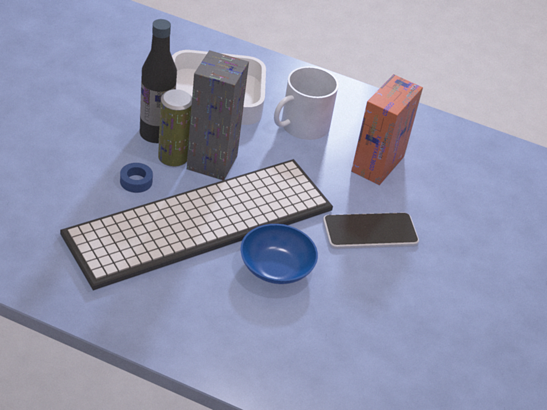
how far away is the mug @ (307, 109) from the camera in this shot 6 feet
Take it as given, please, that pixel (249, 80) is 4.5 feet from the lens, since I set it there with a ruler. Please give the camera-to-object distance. 4.5 feet
